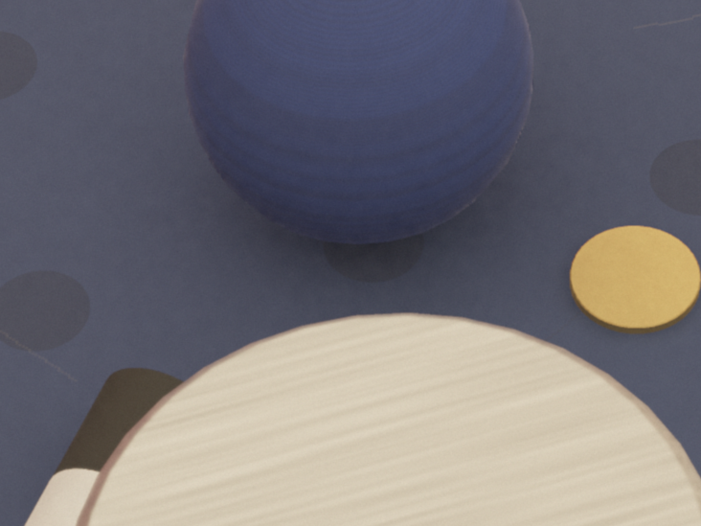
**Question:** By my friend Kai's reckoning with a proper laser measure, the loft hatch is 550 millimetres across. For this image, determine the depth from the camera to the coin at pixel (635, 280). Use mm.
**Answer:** It's roughly 496 millimetres from the lens.

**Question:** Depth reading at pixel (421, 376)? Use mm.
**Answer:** Approximately 357 millimetres.

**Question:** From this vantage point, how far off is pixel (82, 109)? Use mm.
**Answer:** It's about 527 millimetres away.

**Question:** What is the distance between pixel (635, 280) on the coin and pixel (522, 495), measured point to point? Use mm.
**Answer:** Close to 154 millimetres.

